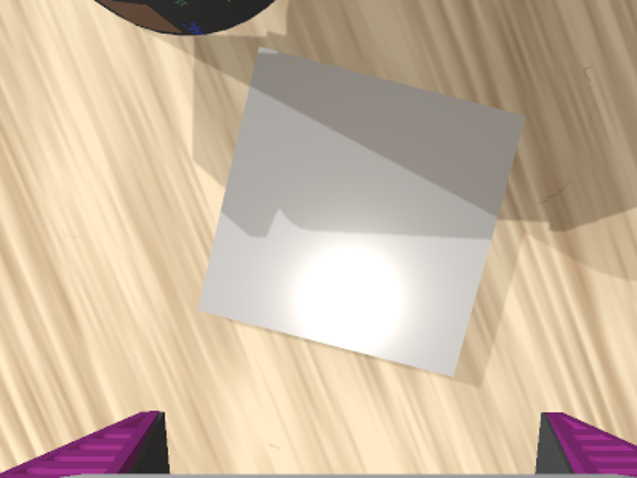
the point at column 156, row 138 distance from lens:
22.4 cm
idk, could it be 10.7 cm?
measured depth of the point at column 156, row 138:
22.4 cm
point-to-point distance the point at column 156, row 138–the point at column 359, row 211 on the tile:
6.3 cm
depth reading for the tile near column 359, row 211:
21.2 cm
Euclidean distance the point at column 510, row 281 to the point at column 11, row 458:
16 cm
